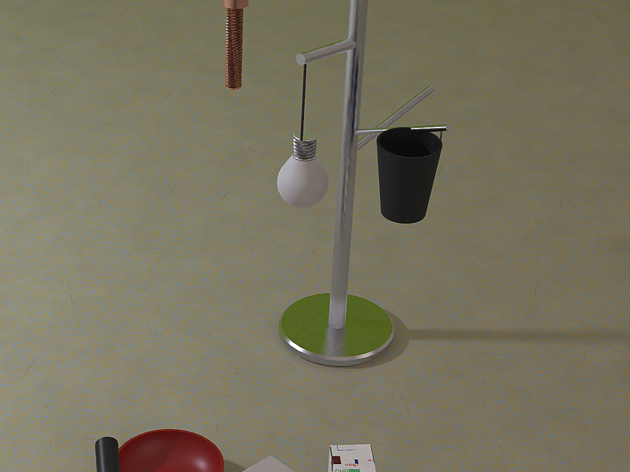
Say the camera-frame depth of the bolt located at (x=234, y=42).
about 181cm
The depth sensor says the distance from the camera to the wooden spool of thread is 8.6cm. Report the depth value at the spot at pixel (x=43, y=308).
about 190cm
